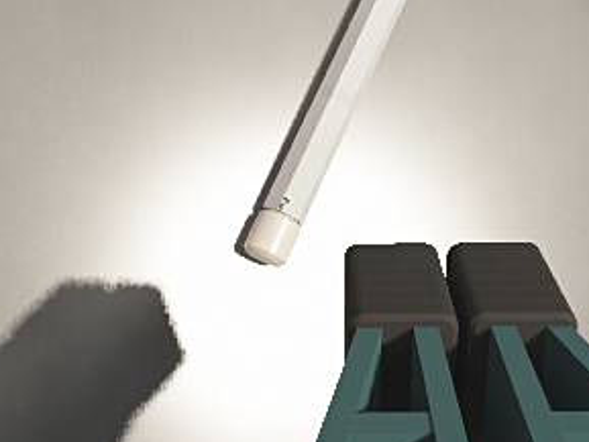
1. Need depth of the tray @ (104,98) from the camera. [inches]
6.3 inches
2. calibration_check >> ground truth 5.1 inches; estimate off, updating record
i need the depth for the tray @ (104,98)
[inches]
5.1 inches
